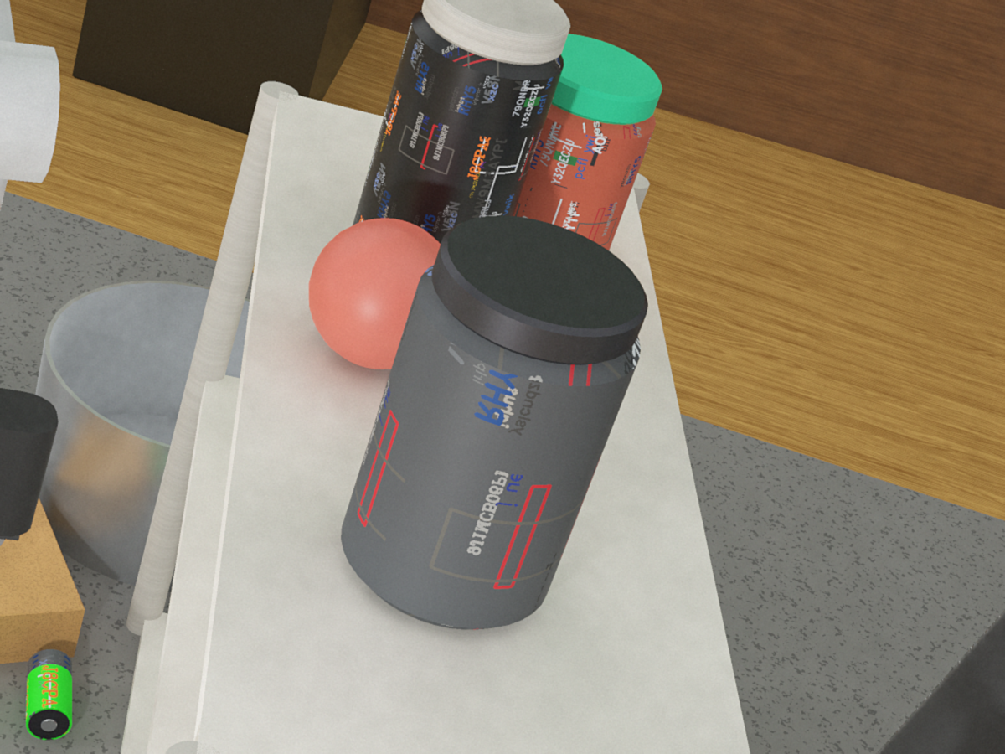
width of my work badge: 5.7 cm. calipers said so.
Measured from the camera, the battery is 115 cm away.
